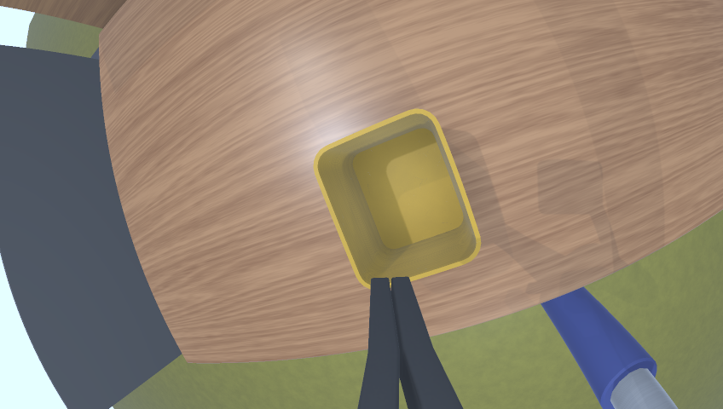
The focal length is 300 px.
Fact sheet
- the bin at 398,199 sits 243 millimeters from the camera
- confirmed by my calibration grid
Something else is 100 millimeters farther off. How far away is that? 343 millimeters
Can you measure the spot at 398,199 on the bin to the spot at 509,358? 1113 millimeters
